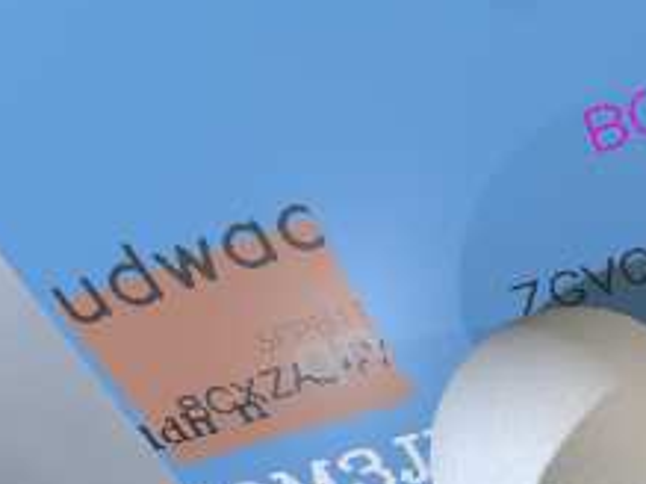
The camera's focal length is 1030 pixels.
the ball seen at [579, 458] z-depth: 12.6cm
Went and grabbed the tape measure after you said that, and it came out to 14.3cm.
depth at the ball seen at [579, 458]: 14.3cm
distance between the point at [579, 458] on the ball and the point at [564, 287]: 4.2cm
